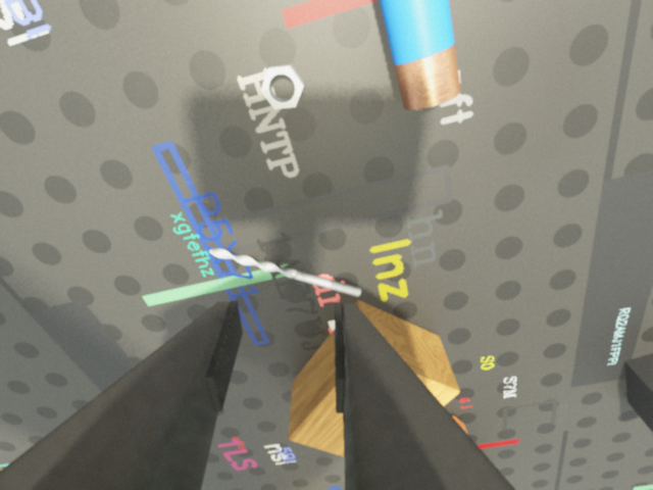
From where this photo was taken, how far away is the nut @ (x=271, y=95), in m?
About 0.093 m.
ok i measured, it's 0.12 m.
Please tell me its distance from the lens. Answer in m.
0.12 m.
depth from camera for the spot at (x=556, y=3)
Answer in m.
About 0.112 m.
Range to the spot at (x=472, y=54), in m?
About 0.119 m.
